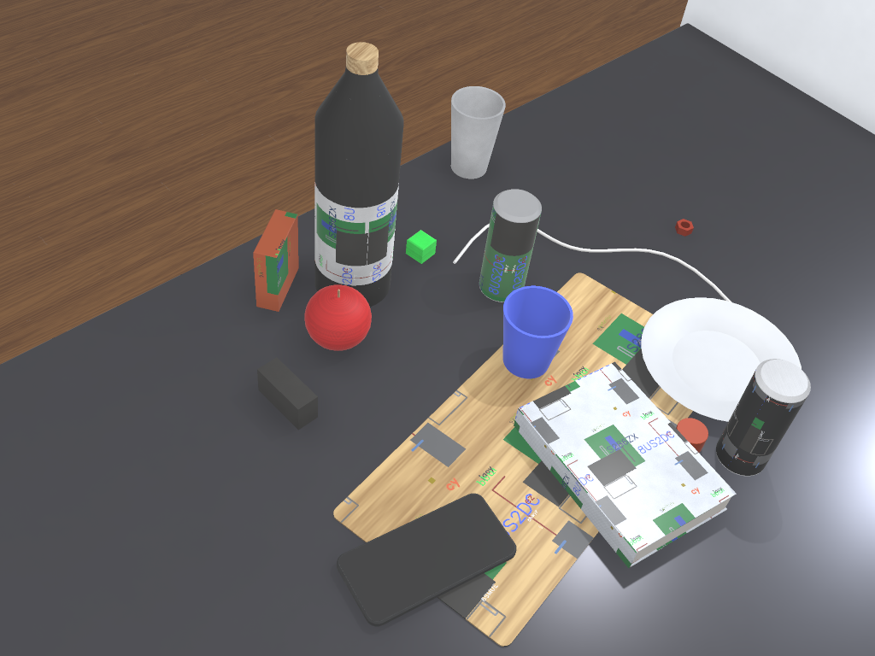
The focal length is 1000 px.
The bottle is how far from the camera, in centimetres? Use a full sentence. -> The distance from the camera to the bottle is 99.6 cm.
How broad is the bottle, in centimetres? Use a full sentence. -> The bottle has a width of 8.4 cm.
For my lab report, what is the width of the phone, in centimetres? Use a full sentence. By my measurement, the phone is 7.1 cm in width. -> The width of the phone is 7.1 cm.
